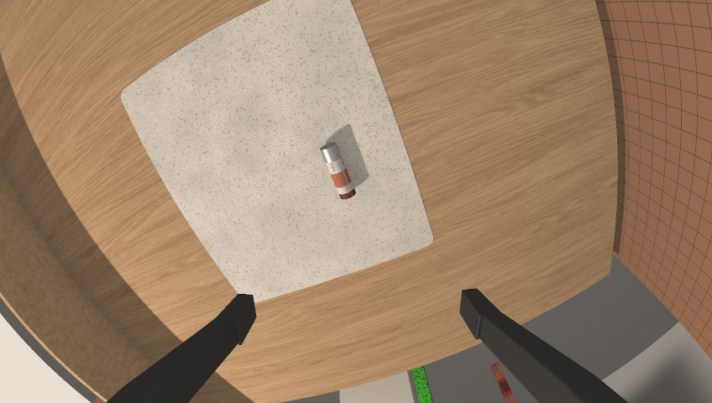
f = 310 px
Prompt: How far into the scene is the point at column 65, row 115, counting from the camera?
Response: 32.1 cm

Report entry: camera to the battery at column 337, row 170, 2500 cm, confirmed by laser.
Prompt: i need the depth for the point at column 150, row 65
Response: 31.5 cm

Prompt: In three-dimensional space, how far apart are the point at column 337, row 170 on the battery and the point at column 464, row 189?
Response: 18 cm

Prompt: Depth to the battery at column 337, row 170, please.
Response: 2500 cm can't be right. It looks like about 37.4 cm.

